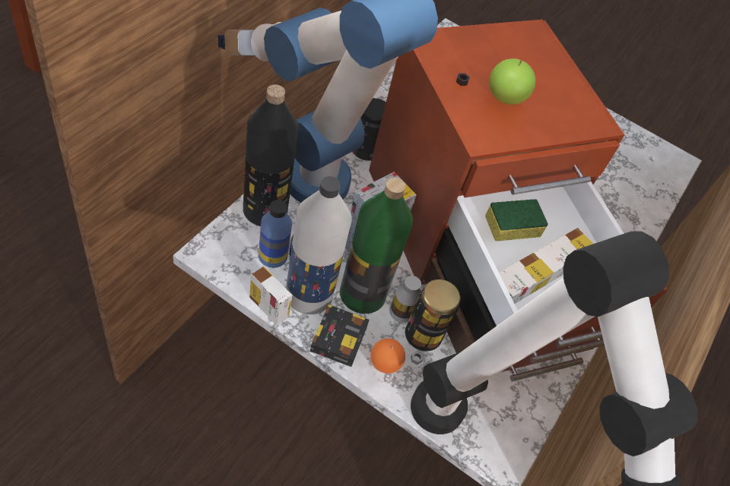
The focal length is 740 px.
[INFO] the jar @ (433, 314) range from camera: 1.22 meters.
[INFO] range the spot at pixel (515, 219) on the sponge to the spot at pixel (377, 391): 0.37 meters.
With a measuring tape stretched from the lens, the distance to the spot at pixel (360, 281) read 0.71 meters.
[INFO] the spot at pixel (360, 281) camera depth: 0.71 meters.
